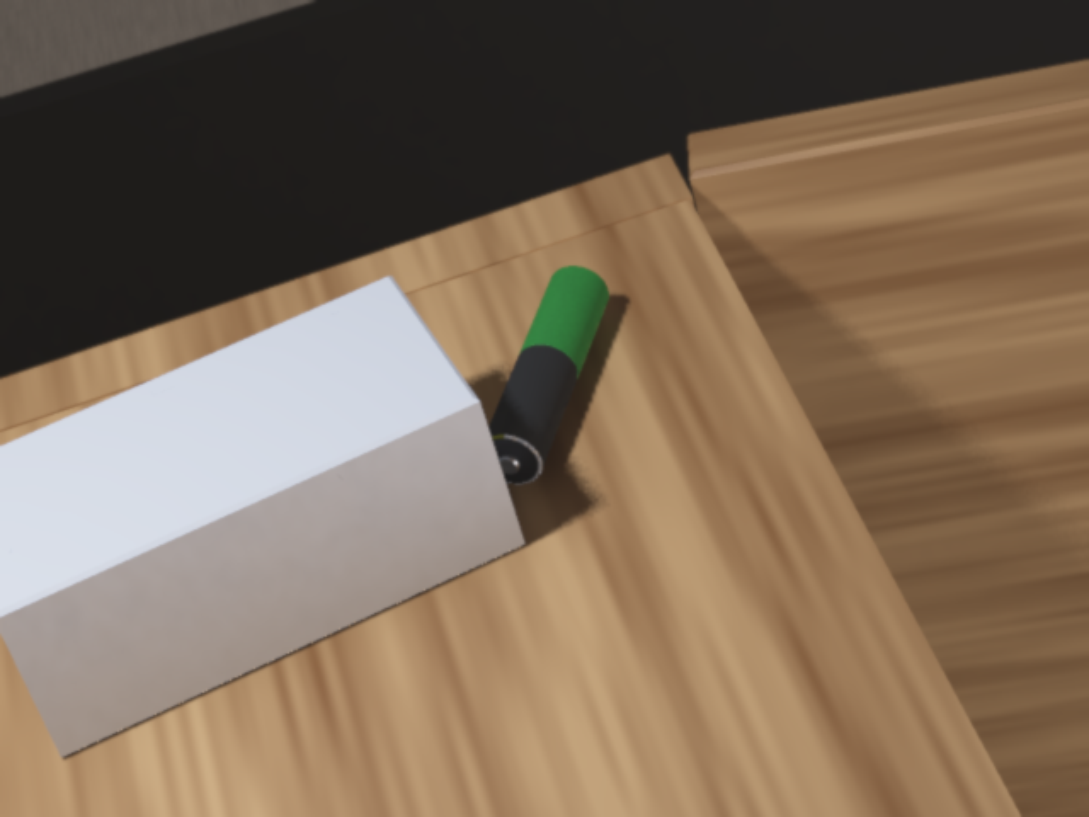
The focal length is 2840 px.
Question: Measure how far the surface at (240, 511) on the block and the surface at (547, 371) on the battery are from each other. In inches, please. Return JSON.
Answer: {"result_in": 2.6}

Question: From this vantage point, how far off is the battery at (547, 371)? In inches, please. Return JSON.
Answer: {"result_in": 18.1}

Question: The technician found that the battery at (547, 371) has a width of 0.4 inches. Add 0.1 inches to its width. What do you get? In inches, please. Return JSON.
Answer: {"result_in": 0.5}

